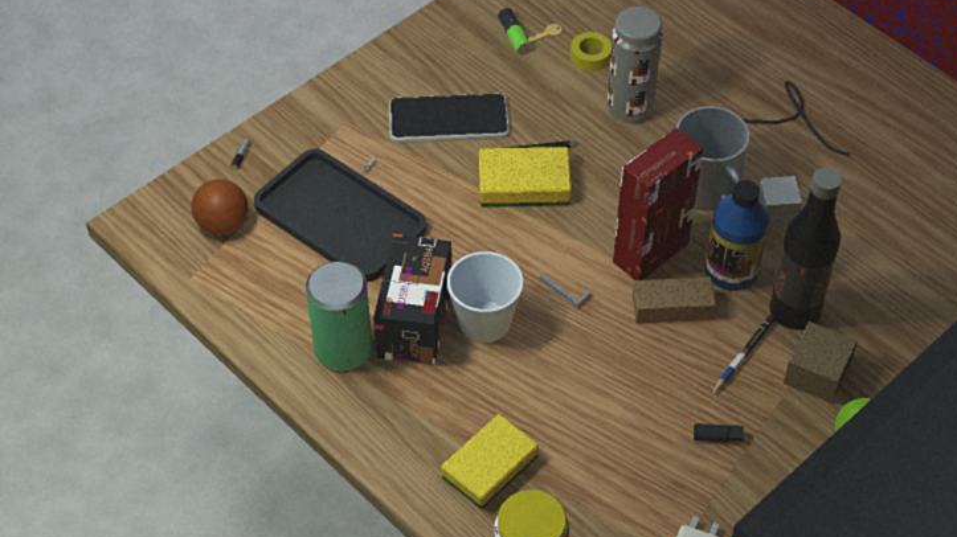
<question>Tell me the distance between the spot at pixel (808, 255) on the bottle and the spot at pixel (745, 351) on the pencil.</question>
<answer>Around 0.14 m.</answer>
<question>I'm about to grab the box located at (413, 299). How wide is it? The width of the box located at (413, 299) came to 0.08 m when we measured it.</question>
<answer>0.08 m wide.</answer>
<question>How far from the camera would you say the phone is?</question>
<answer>The depth is 2.26 m.</answer>
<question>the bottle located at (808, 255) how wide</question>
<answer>0.06 m</answer>
